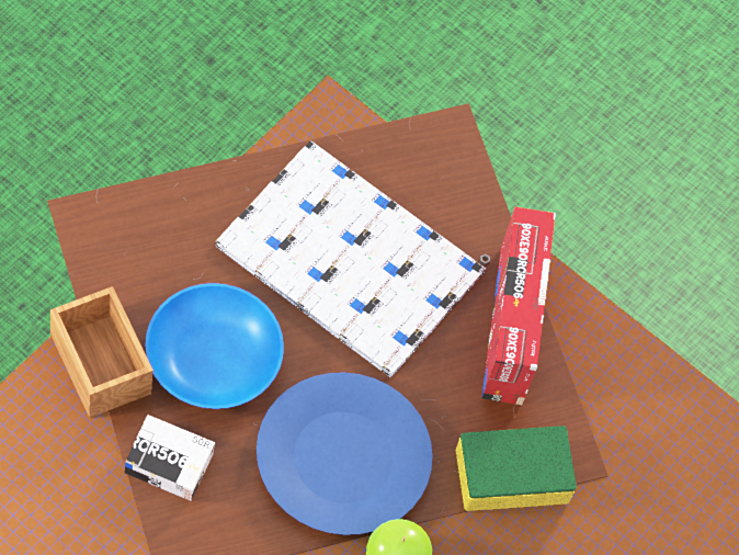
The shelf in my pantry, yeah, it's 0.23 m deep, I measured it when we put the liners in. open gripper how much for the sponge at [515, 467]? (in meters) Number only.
0.08
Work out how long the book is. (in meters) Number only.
0.23
